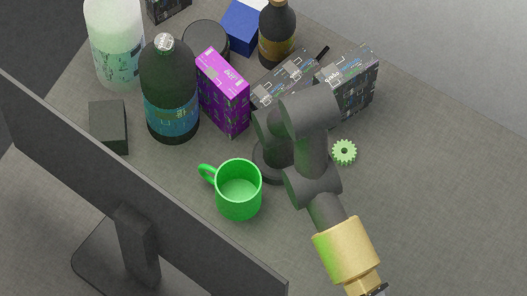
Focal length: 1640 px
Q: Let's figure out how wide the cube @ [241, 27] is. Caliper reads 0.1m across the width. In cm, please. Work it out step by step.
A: Real size = 10.0 cm, as given
Answer: 10.0 cm
